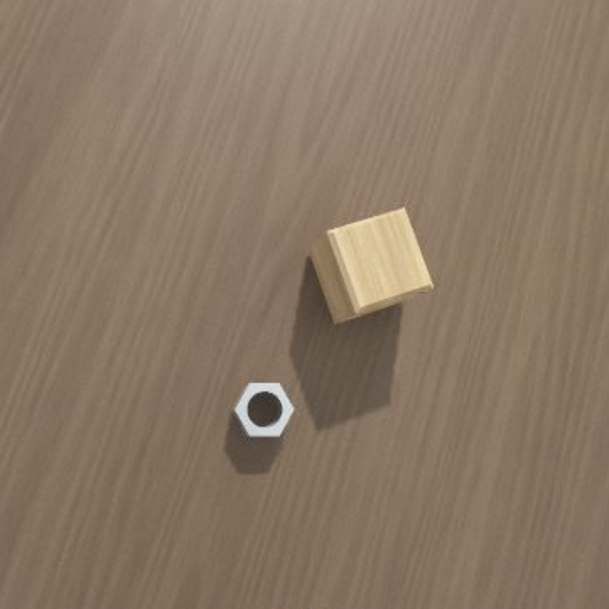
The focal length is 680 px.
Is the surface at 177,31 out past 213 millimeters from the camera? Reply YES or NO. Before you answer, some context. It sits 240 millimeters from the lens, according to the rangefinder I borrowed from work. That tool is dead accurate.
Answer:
YES
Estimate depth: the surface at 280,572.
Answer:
218 millimeters
